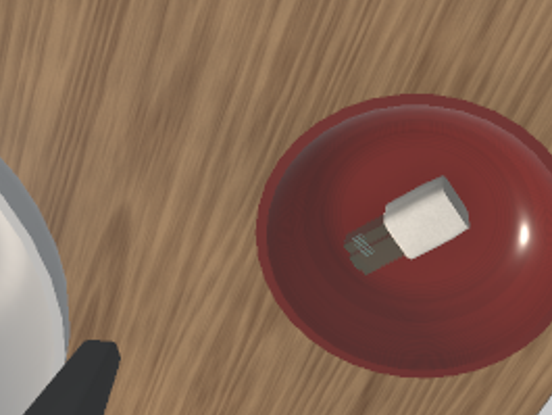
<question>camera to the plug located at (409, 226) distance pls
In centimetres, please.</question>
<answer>17.7</answer>
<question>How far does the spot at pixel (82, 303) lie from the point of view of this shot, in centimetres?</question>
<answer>23.8</answer>
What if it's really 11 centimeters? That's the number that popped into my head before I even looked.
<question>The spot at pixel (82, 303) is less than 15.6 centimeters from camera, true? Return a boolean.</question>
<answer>false</answer>
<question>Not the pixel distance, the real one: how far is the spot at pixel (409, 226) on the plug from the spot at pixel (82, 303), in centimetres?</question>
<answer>12.1</answer>
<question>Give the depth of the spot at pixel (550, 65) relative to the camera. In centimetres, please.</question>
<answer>16.4</answer>
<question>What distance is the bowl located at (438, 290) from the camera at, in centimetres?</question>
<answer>19.9</answer>
